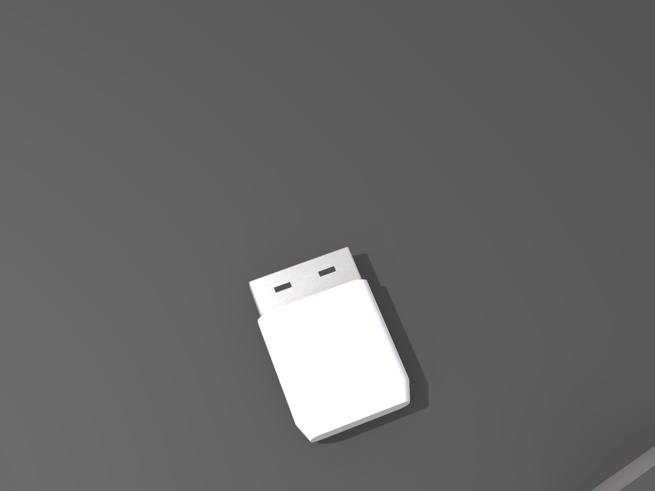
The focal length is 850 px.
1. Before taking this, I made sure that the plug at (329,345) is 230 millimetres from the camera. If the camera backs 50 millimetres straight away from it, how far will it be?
280 millimetres
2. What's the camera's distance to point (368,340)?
~231 millimetres
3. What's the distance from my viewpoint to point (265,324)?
~233 millimetres
